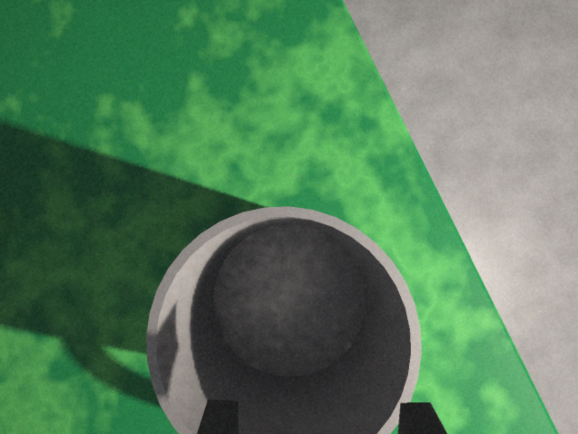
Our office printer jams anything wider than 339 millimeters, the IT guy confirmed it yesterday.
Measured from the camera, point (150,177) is 268 millimeters away.
